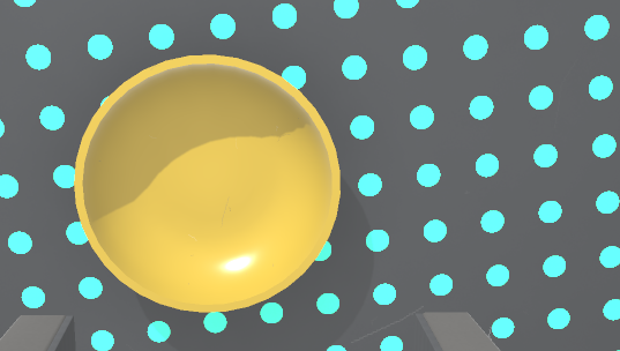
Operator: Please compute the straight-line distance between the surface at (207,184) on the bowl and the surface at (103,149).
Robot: I get 42 millimeters.
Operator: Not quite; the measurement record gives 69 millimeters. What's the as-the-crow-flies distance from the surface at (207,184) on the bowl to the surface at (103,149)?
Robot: 69 millimeters
